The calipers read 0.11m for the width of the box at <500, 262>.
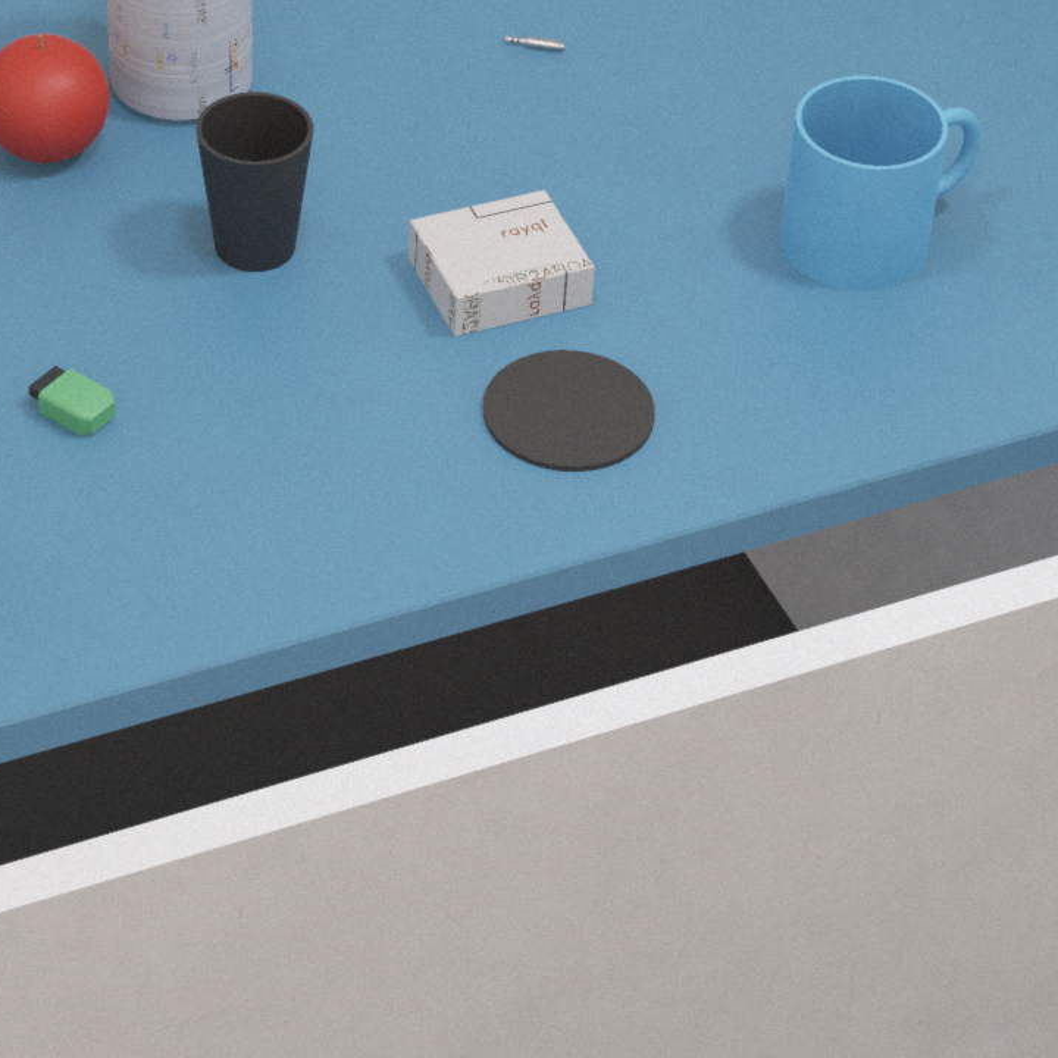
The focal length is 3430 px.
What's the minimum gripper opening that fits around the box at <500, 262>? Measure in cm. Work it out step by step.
Physical span = 11.0 cm, as given
So the width is 11.0 cm.
